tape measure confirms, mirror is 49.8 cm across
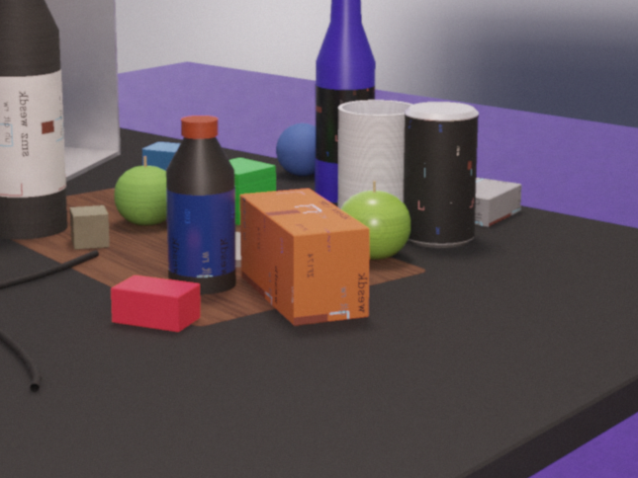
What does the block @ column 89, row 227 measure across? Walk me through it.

Depth ≈ 134.5 cm
Endpoints: (70, 228), (108, 226)
Apparent size = √((108 − 70)² + (228 − 226)²) = 38 px
Focal length ≈ 1510 px
Real size = depth × apparent size / focal length = 134.5 × 38 / 1510 = 3.4 cm
